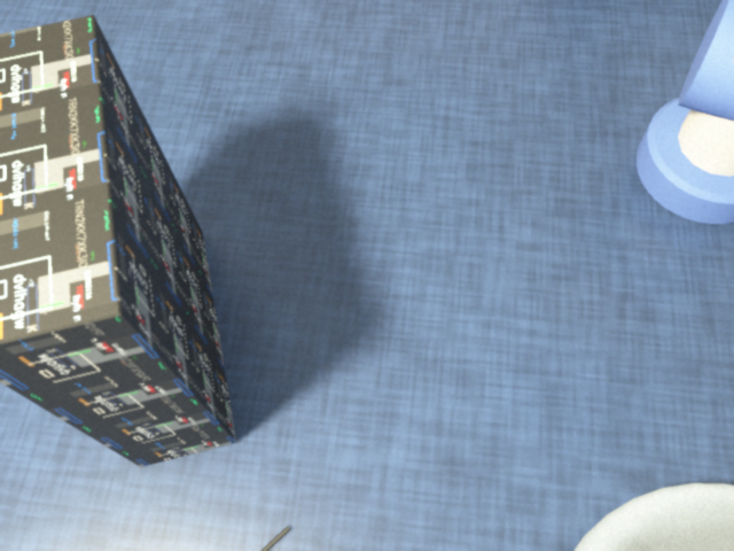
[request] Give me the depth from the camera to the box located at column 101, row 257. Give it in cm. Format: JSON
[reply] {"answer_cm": 27.5}
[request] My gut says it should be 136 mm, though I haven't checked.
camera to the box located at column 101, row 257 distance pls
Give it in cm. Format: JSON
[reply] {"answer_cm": 27.5}
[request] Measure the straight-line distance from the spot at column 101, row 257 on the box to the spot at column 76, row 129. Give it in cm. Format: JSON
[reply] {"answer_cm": 6.9}
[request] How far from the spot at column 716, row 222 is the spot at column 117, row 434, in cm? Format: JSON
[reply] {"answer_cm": 43.1}
